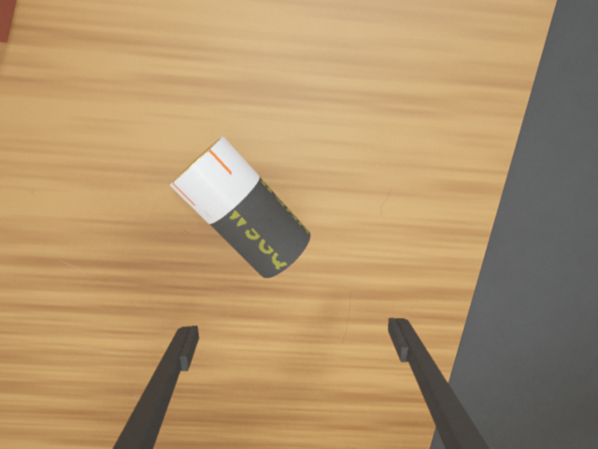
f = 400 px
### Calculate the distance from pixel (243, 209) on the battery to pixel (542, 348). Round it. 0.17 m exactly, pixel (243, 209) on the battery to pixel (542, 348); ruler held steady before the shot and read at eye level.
0.17 m

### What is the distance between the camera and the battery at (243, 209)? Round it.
about 0.14 m

